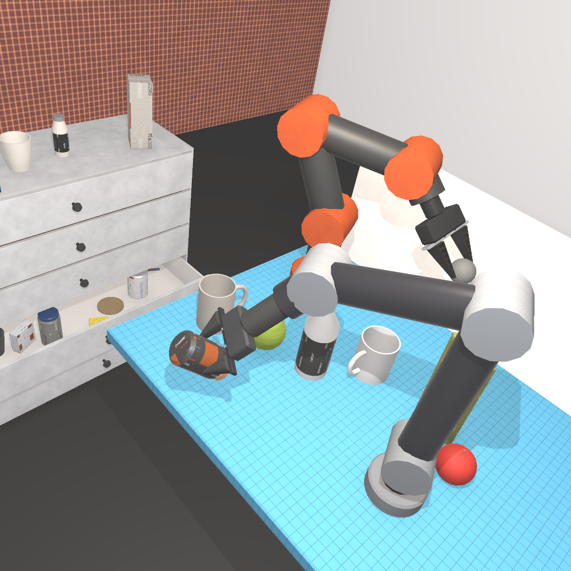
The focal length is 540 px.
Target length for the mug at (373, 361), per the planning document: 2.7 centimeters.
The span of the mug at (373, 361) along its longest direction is 11.9 centimeters.
